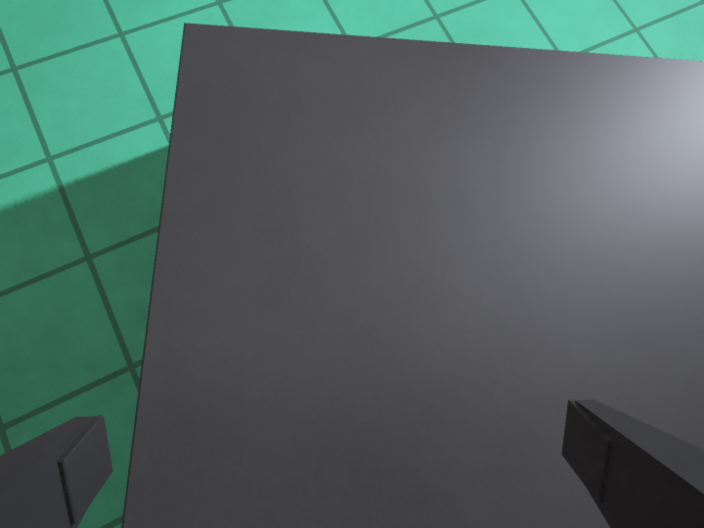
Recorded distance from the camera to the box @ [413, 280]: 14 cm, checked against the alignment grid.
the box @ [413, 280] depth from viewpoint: 14 cm.
